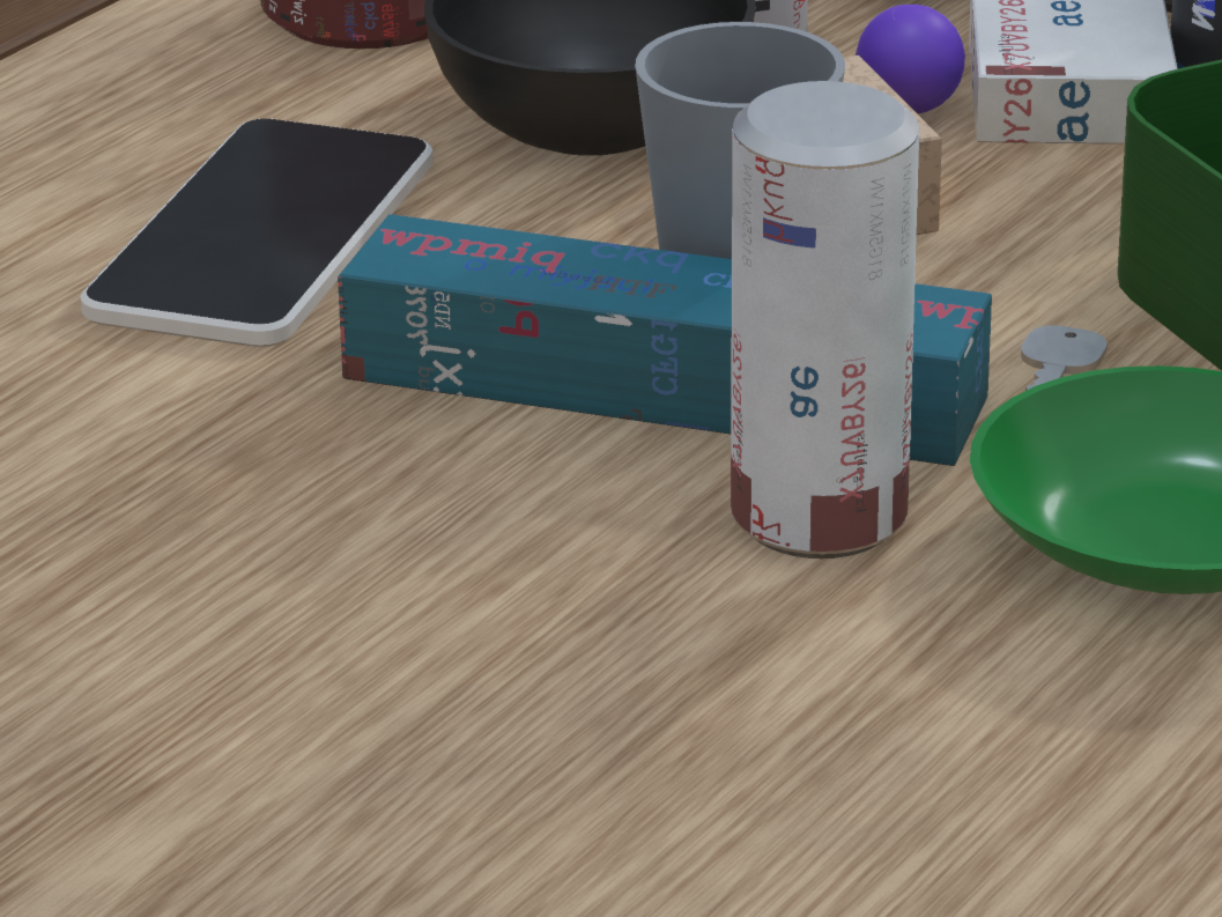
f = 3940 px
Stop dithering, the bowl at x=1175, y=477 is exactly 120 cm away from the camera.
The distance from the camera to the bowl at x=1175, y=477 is 120 cm.
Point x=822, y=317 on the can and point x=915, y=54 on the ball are 31 cm apart.
